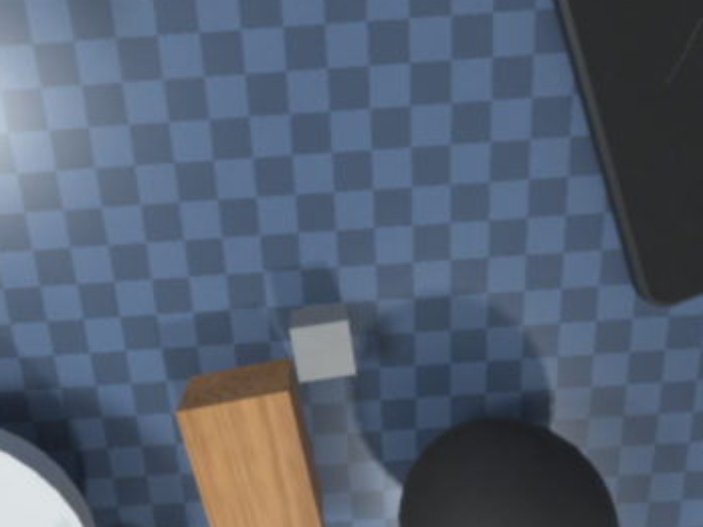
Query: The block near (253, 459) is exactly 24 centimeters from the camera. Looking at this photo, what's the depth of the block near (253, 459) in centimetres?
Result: 24 centimeters
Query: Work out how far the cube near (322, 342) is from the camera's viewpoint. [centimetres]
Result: about 24 centimeters
